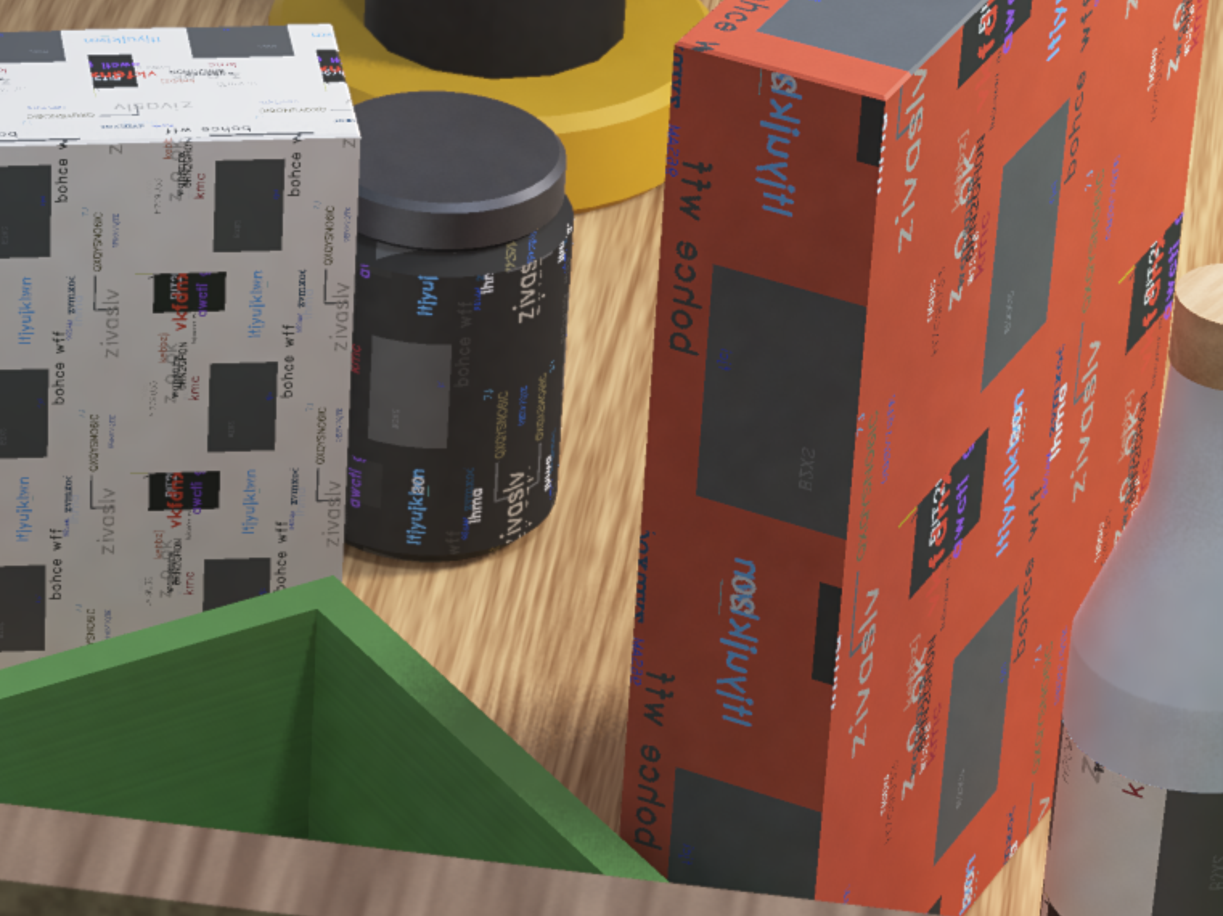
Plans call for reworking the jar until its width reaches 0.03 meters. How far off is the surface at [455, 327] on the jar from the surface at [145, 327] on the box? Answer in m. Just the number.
0.12
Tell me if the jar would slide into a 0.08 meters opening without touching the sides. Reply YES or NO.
YES
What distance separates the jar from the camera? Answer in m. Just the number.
1.78
